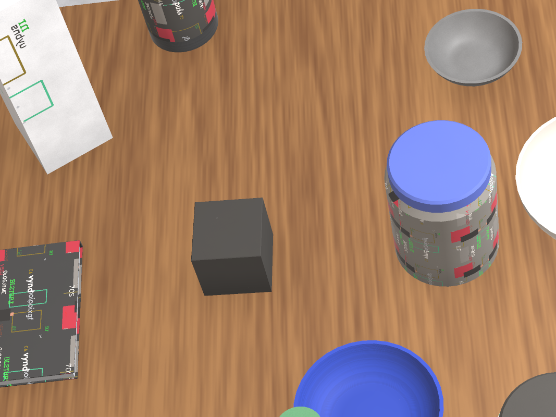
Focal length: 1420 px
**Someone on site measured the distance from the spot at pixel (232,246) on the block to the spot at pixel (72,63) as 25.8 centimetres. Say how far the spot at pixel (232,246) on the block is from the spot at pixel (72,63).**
I get 25.8 centimetres.

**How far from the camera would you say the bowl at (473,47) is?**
The camera is 154.1 centimetres from the bowl at (473,47).

